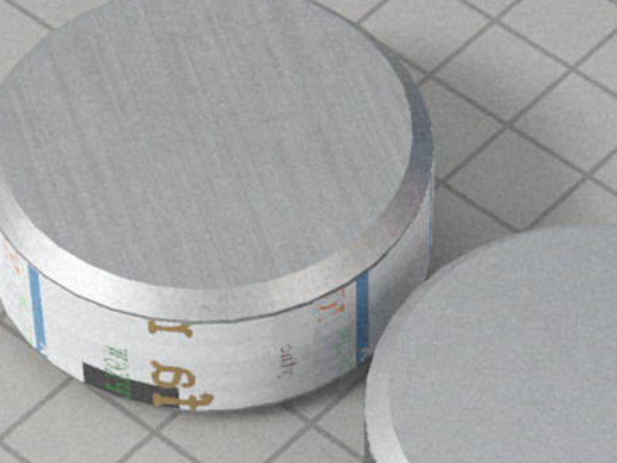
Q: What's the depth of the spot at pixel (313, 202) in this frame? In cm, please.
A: 66.6
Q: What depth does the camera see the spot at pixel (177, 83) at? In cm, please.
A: 68.6
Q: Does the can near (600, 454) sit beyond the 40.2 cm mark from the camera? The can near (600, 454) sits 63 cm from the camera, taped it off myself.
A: yes
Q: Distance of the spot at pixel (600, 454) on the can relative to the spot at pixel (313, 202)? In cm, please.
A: 7.7
